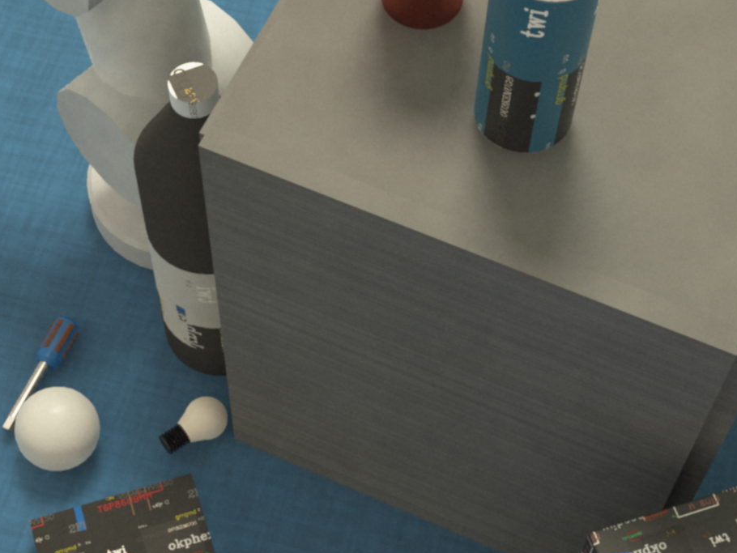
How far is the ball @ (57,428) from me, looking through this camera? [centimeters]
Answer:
~114.3 centimeters
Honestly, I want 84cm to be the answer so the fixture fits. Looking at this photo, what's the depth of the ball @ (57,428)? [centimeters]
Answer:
~114.3 centimeters
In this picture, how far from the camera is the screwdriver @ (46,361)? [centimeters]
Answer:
~121.5 centimeters
